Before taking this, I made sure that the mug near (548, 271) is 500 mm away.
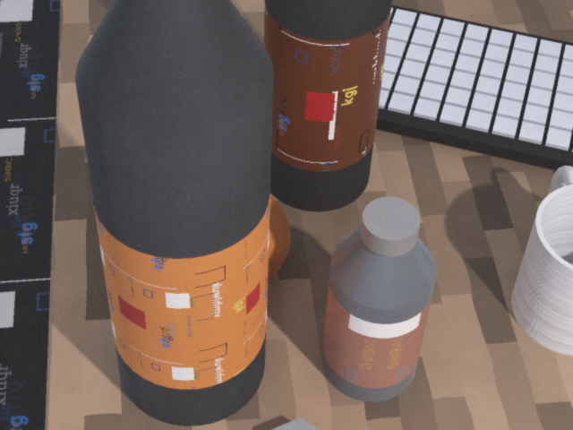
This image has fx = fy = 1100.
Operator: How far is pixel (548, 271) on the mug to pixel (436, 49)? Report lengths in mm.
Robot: I get 199 mm.
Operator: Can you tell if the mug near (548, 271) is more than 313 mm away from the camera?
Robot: Yes.
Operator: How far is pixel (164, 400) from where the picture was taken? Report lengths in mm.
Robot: The camera is 485 mm from pixel (164, 400).
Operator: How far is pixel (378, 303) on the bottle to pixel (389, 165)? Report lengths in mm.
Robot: Straight line: 168 mm.
